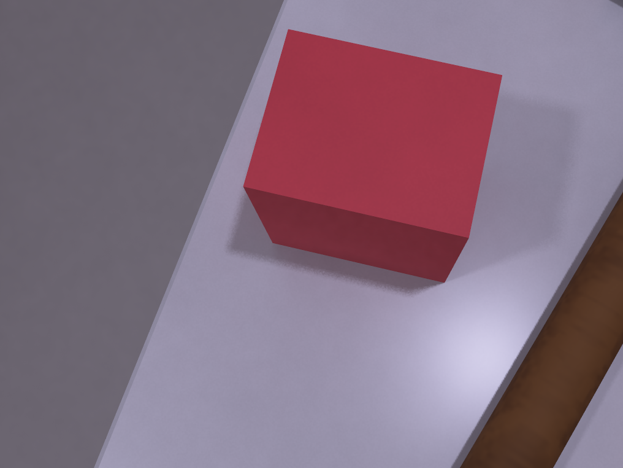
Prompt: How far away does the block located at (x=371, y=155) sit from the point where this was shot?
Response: 229 millimeters

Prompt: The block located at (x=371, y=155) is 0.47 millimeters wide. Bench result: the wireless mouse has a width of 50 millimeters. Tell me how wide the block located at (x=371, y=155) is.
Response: I think there's been a mix-up: it looks like 63 millimeters, not 0.47 millimeters.

